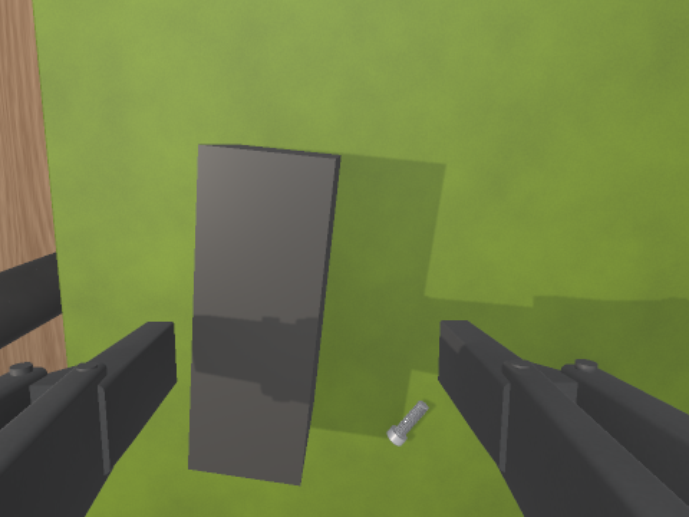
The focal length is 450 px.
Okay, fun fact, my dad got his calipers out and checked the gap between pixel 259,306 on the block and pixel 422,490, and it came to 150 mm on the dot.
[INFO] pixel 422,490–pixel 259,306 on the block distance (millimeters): 150
